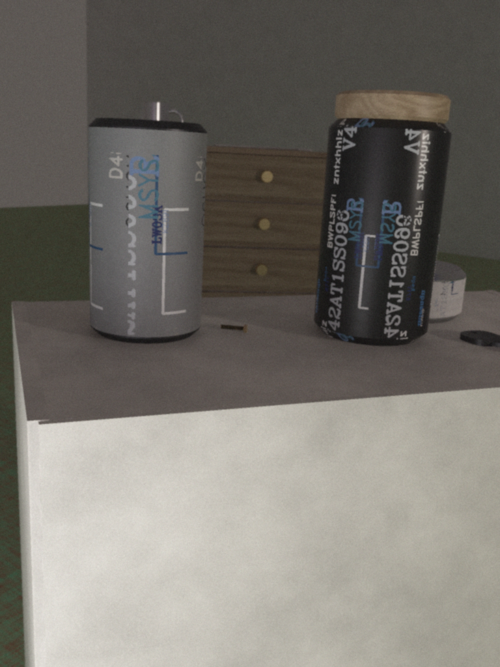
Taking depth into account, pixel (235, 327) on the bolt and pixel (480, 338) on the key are 15.3 cm apart.
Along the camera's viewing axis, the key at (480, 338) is 43.4 cm out.
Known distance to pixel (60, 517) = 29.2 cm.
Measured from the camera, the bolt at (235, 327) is 43.2 cm away.
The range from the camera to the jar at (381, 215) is 39.3 cm.
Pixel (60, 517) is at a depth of 29.2 cm.
